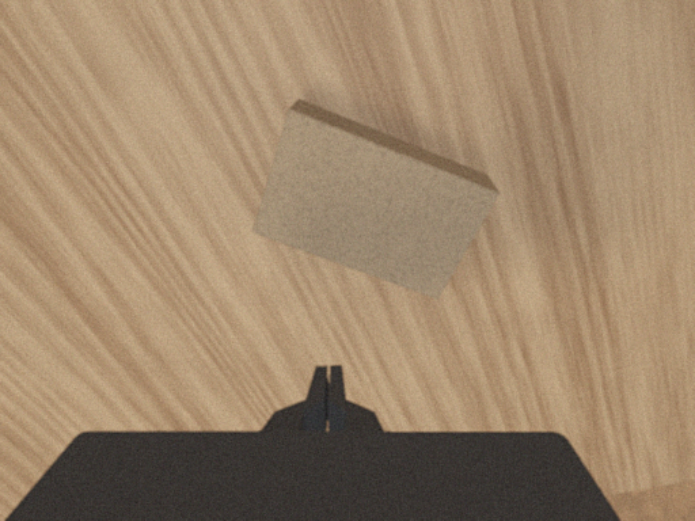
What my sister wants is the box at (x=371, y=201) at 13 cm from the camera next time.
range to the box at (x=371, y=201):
20 cm
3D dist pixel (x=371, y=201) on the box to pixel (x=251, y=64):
9 cm
